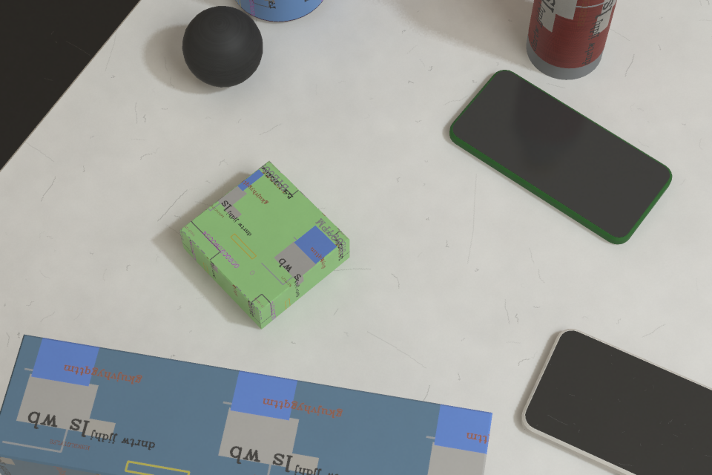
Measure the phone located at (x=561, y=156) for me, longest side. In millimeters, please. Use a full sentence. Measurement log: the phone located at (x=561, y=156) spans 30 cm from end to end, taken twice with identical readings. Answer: The longest visible dimension of the phone located at (x=561, y=156) is 300 millimeters.
